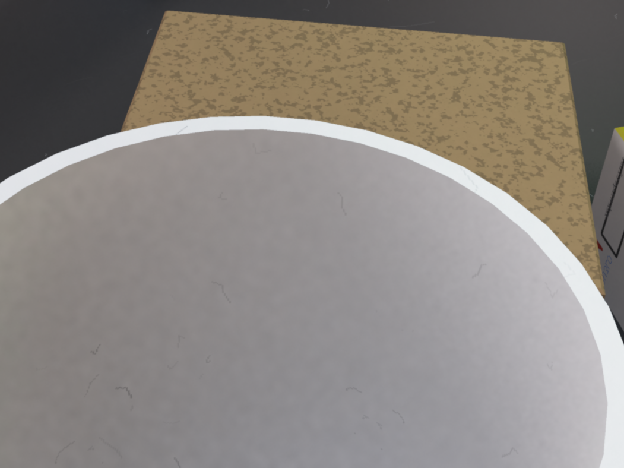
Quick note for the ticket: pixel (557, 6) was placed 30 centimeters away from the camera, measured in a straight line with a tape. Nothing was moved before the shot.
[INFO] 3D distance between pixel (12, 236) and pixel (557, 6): 22.4 centimeters
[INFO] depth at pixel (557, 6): 30 centimeters
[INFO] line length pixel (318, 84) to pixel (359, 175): 7.5 centimeters
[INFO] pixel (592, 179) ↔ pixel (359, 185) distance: 13.5 centimeters
